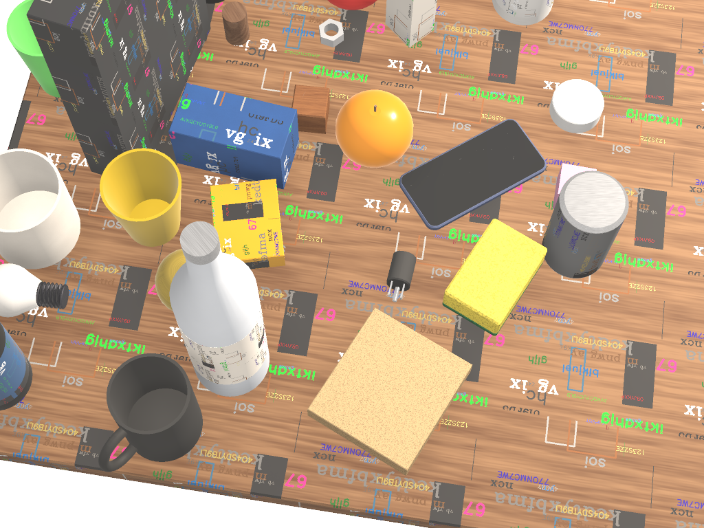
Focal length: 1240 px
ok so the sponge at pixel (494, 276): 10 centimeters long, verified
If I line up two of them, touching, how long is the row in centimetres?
20 centimeters

